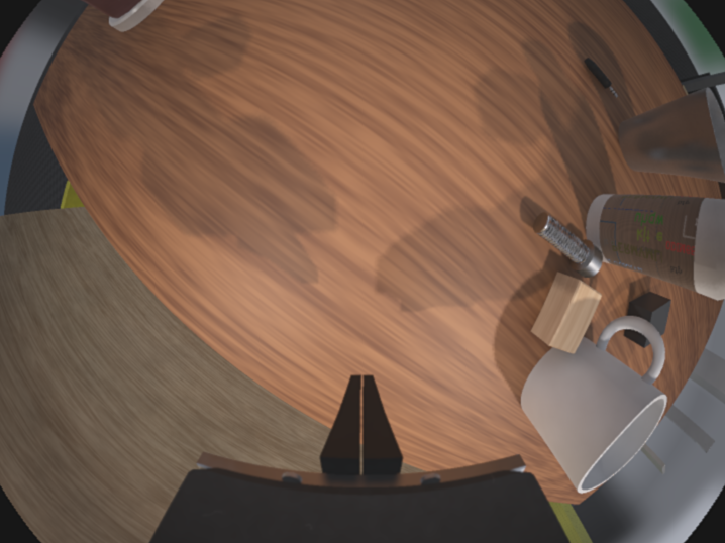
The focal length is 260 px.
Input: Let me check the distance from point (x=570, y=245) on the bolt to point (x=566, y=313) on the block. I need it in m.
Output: 0.045
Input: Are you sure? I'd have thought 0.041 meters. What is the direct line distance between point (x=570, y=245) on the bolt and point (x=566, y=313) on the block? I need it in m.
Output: 0.045
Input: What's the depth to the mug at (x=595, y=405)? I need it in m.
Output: 0.103
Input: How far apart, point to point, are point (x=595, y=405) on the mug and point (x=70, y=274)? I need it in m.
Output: 0.713
